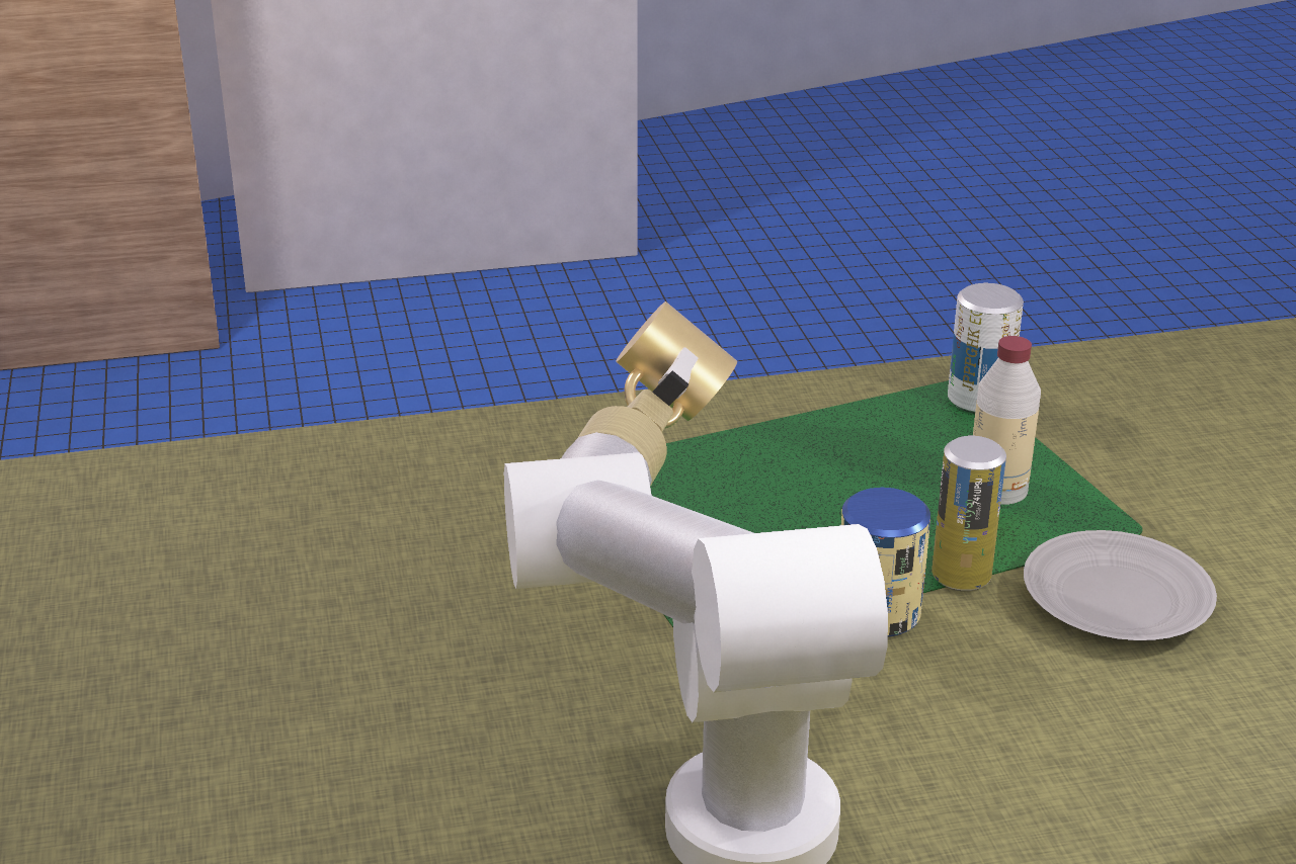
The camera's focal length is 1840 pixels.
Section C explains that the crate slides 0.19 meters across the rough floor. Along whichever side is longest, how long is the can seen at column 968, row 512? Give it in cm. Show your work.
Depth ≈ 159.9 cm
Edges: (960, 590), (977, 436)
Size in pixels = √((977 - 960)² + (590 - 436)²) = 155 px
Physical size = depth · size in pixels / focal length = 159.9 · 155 / 1840 = 13.5 cm
